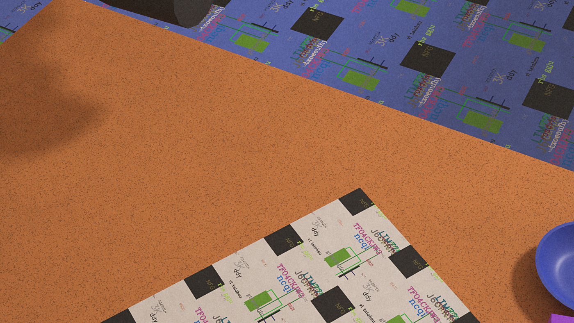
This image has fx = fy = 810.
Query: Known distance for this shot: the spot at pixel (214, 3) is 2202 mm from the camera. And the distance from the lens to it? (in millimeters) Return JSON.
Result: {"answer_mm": 2202}
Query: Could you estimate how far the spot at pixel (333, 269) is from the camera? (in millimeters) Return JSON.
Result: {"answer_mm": 727}
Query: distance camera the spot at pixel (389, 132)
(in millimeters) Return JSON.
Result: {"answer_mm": 835}
